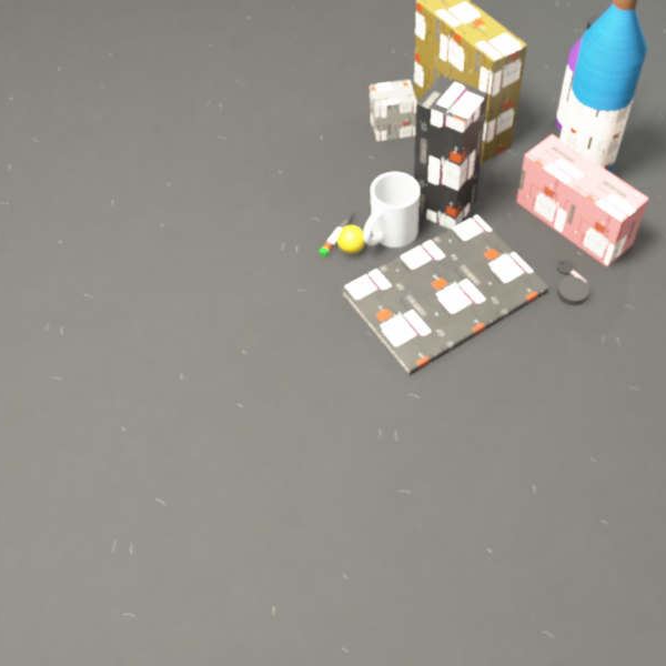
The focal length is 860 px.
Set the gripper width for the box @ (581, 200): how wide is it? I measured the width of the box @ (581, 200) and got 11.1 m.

It looks closer to 11.1cm, so I'd double-check that 11.1 m.

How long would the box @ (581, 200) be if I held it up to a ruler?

About 18.9cm.

